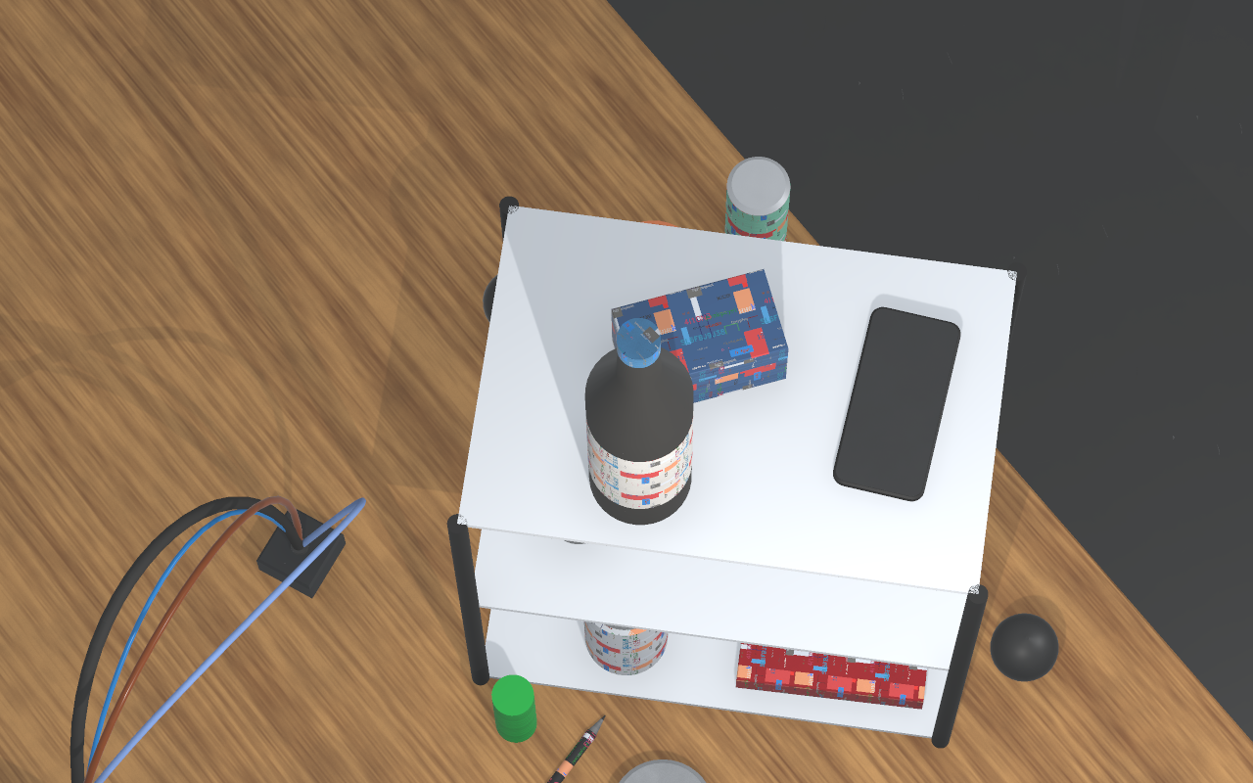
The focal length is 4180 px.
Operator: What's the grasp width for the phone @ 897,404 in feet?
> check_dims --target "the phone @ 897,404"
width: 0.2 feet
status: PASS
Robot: 0.2 feet
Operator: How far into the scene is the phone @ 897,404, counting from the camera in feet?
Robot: 9.1 feet
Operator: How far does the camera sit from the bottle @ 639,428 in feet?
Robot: 8.5 feet
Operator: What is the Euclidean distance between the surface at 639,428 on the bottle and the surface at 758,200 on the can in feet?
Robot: 1.9 feet
